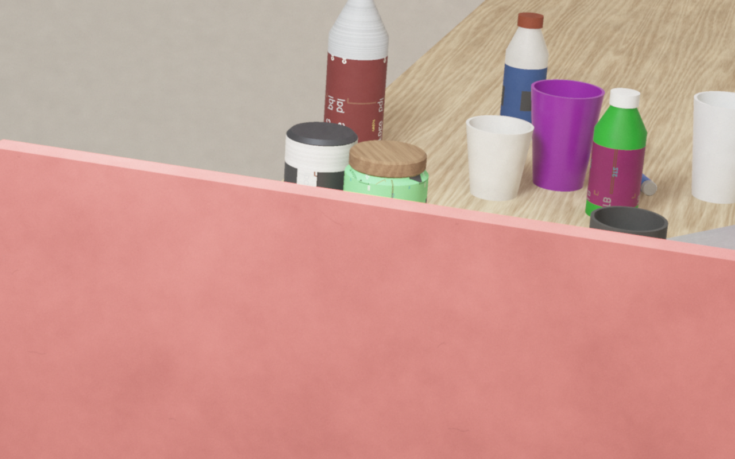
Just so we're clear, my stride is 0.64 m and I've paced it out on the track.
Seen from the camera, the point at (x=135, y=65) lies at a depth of 4.774 m.
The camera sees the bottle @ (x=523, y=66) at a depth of 1.975 m.
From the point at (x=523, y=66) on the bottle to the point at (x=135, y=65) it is 2.933 m.
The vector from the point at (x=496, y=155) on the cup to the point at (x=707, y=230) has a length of 0.228 m.
